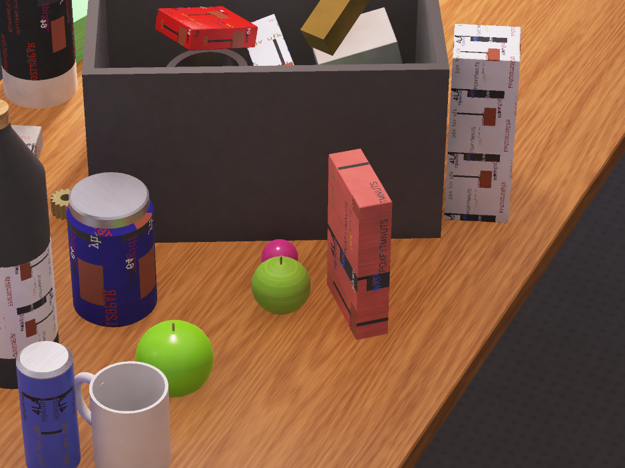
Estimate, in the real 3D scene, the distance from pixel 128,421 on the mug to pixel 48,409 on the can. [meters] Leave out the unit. 0.07
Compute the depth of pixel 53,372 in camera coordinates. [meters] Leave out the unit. 2.05
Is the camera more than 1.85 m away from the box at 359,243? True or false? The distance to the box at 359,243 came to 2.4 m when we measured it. True.
